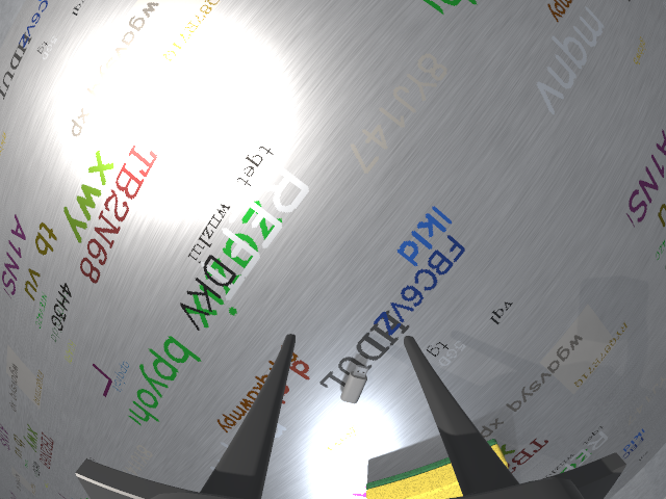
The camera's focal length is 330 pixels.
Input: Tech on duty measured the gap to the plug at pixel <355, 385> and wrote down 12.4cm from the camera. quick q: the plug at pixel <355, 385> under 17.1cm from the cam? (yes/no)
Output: Yes.
